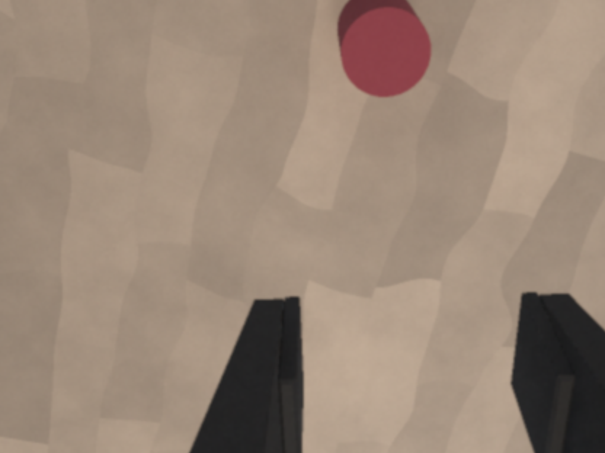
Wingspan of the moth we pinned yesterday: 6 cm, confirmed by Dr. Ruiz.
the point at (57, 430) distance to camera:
50 cm.
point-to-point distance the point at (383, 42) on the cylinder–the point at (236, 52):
9 cm.
